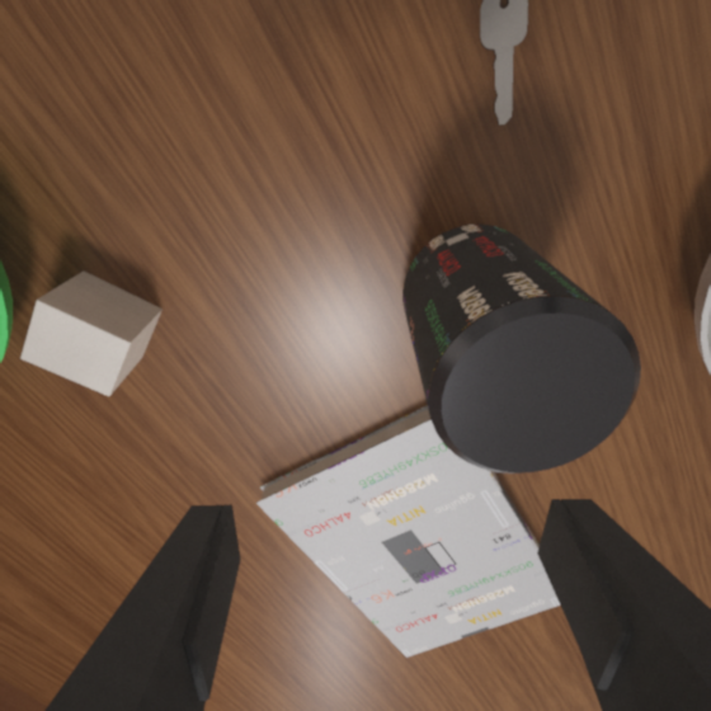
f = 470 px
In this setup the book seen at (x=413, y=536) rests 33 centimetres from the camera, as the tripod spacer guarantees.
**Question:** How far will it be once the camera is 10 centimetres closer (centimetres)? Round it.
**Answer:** 23 centimetres

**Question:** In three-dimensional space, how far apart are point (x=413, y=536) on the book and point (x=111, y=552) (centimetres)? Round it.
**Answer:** about 23 centimetres

